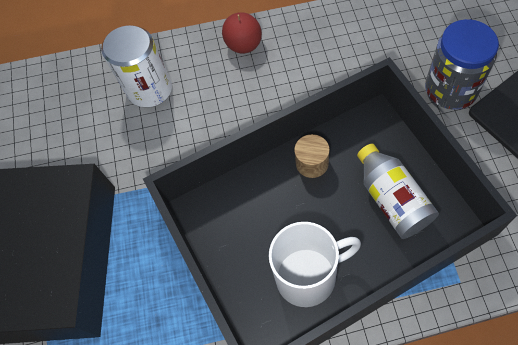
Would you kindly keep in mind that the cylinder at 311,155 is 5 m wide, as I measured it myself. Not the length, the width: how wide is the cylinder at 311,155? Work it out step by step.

5 m can't be right, so I'll go by the picture.
Depth ~ 72.5 cm
Opposite edges: (295, 156), (328, 156)
Apparent size = 328 - 295 = 33 px
Focal length ~ 500 px
Actual size = depth * apparent size / focal length = 72.5 * 33 / 500 = 4.8 cm
